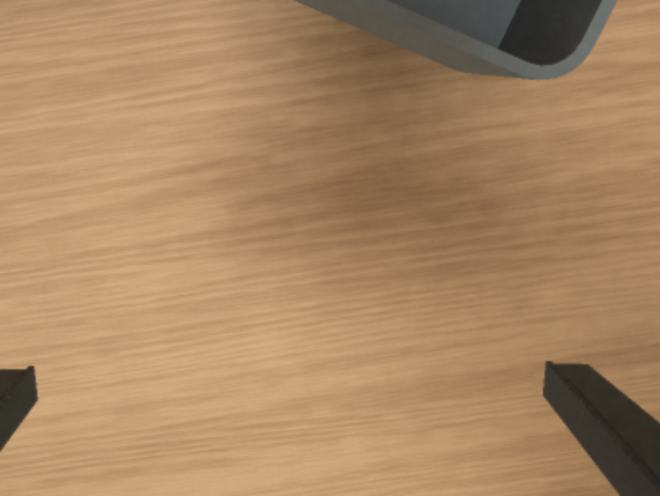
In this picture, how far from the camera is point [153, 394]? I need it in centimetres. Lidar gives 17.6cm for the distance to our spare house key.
26.7

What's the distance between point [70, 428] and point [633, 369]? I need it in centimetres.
23.4

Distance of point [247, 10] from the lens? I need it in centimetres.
22.8

